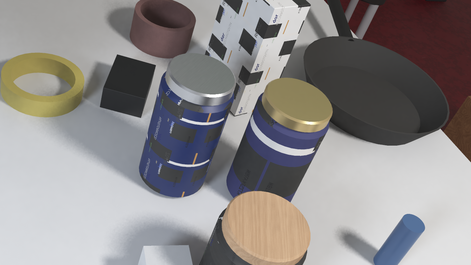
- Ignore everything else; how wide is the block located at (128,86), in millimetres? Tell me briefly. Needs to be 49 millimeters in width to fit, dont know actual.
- Probably around 55 millimeters.
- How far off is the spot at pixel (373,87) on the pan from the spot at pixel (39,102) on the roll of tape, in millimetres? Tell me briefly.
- Somewhere around 537 millimeters.
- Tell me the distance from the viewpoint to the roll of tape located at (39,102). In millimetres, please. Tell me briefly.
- 685 millimeters.
